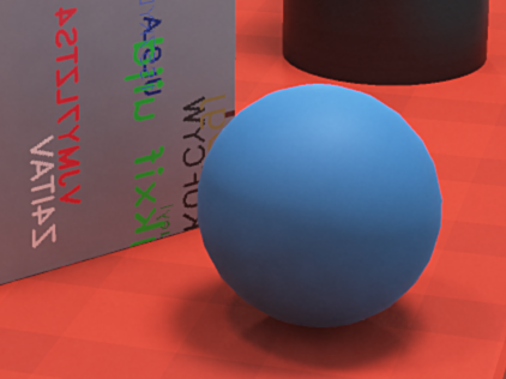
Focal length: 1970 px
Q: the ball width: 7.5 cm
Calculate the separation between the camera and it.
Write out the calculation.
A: True size = 7.5 cm, as given
Opposite edges: (233, 119), (406, 292)
Apparent size = √((406 − 233)² + (292 − 119)²) = 245 px
Depth = focal length × true size ÷ apparent size = 1970 × 7.5 ÷ 245 = 60.3 cm
